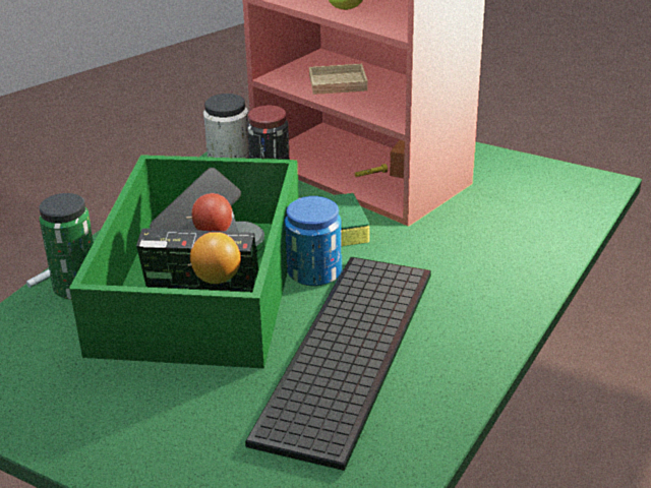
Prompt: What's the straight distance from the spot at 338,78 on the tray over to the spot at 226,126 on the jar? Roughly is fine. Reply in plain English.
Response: The segment joining the spot at 338,78 on the tray and the spot at 226,126 on the jar has a length of 21 centimeters.

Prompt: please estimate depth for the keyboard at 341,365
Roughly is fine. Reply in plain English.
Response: The keyboard at 341,365 is at a depth of 141 centimeters.

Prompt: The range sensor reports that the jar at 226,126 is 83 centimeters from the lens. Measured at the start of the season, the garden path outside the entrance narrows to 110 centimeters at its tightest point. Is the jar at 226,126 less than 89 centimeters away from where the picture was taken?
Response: Yes

